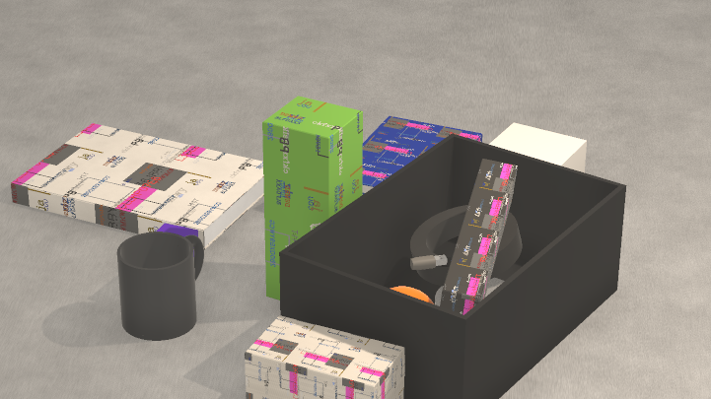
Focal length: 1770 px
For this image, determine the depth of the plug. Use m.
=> About 1.71m.
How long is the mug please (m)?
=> Roughly 0.11m at its longest.
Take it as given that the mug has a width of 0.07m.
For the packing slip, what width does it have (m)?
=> From what you told me, 0.07m.
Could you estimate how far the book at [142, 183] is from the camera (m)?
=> 1.89m.
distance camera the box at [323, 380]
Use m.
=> The camera is 1.5m from the box at [323, 380].
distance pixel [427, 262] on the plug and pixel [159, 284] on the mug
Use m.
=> 0.25m
